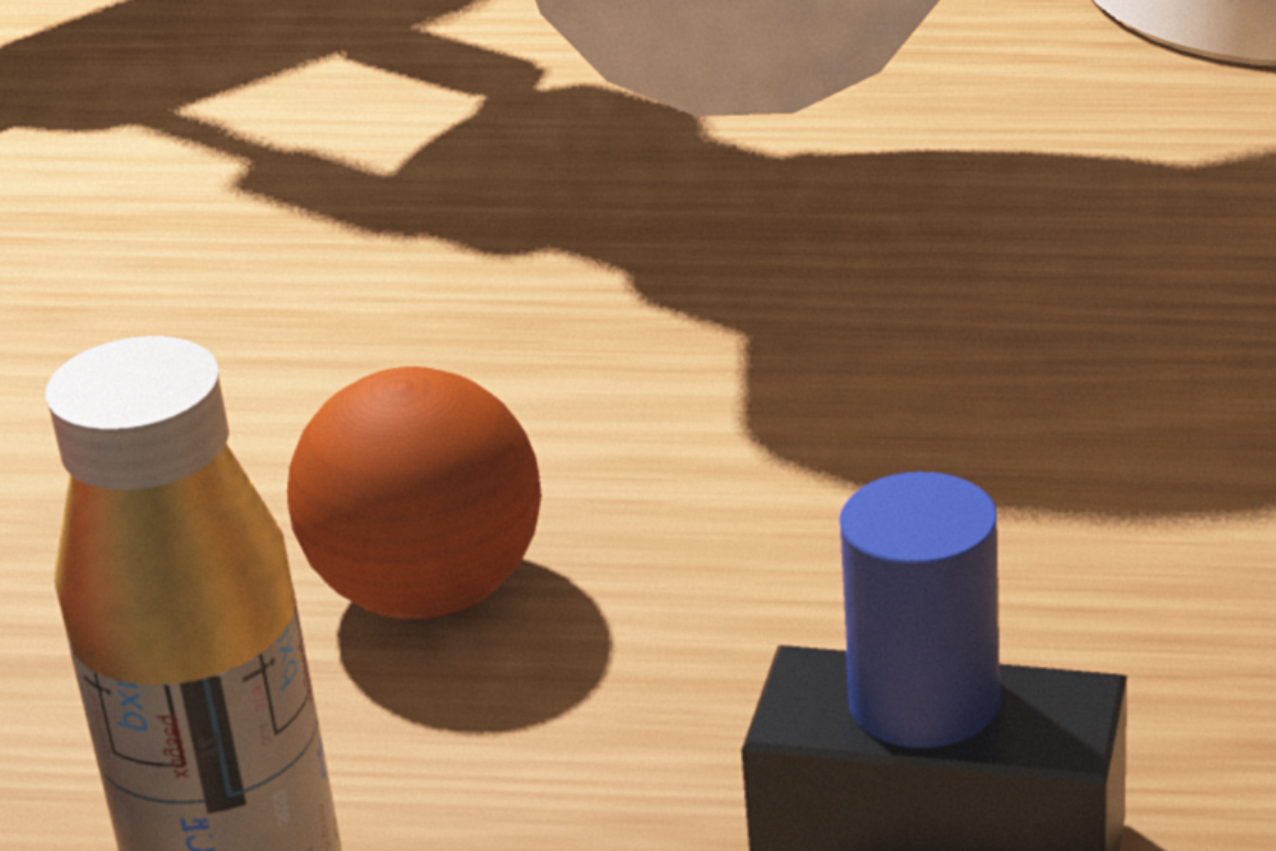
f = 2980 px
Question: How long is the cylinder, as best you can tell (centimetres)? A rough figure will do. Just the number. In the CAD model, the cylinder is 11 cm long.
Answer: 11

